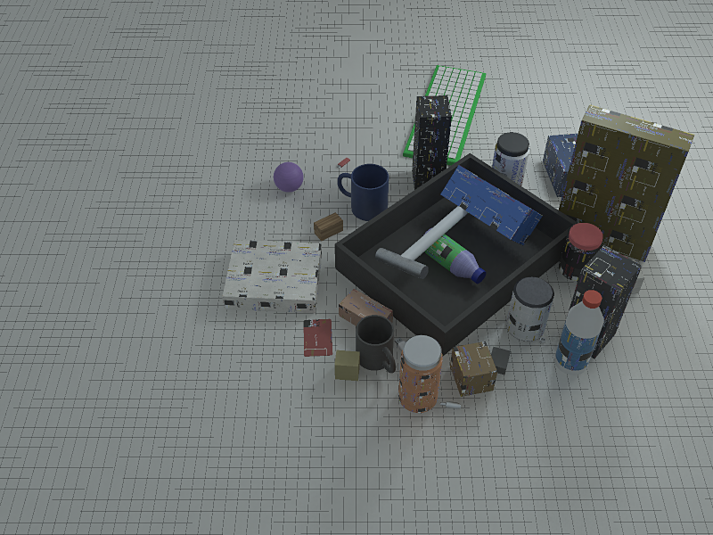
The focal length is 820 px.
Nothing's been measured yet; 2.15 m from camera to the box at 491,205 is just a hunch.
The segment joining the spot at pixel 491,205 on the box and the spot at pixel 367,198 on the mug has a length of 0.26 m.
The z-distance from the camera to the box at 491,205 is 1.66 m.
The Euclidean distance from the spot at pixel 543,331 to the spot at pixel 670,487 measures 0.35 m.
